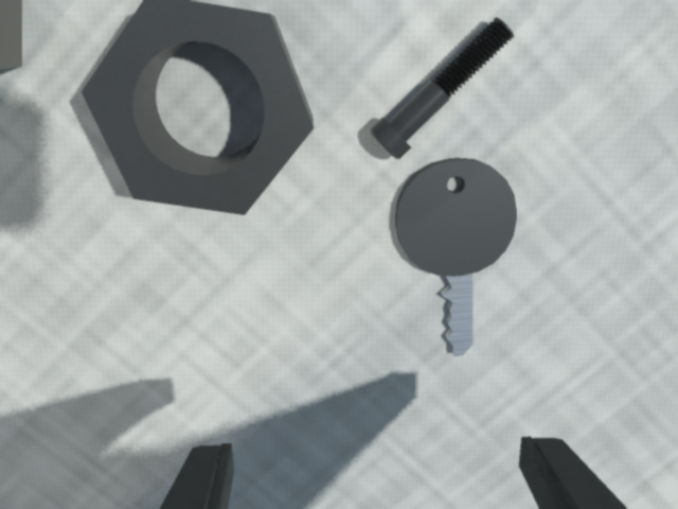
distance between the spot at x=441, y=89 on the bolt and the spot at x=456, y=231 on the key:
3 cm
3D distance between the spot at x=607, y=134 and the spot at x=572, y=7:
3 cm
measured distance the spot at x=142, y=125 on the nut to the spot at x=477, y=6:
7 cm
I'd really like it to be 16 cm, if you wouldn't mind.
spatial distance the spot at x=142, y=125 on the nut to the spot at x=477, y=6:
7 cm
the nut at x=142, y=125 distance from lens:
13 cm
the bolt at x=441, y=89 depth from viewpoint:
14 cm
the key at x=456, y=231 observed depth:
15 cm
